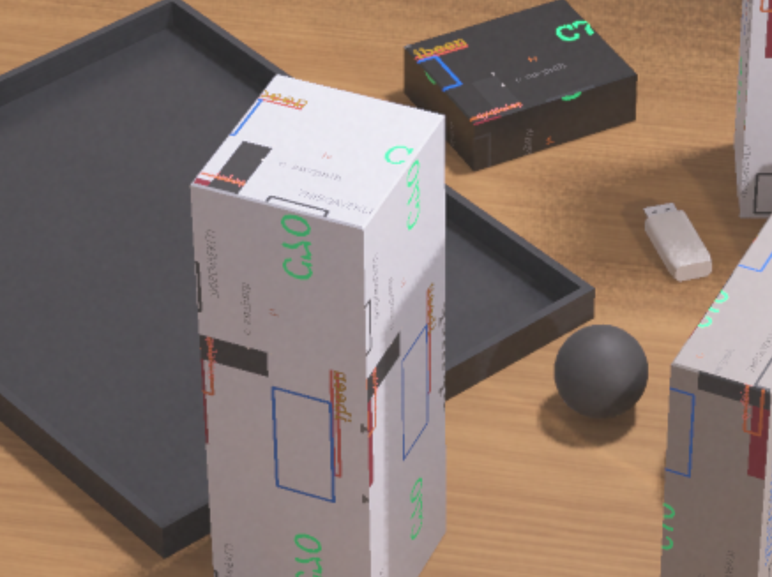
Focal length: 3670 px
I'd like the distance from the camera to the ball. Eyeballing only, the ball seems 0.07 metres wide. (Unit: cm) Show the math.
Real size ≈ 3.9 cm
Endpoints: (553, 372), (647, 372)
Size in the image = 647 − 553 = 94 px
Depth = focal length × real size ÷ size in the image = 3670 × 3.9 ÷ 94 = 152.3 cm
